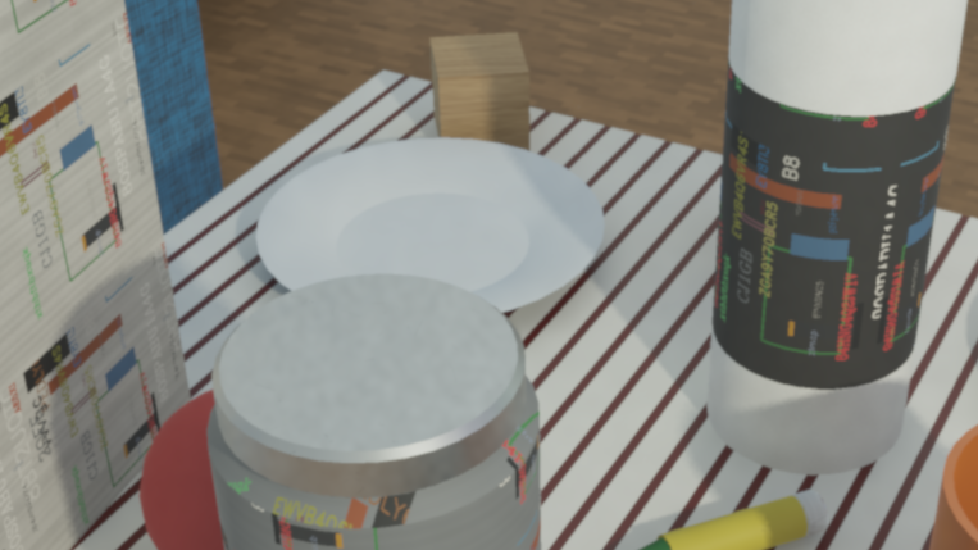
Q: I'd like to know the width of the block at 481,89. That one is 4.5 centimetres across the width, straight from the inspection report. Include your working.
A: Real size = 4.5 cm (from the question)
Answer: 4.5 cm
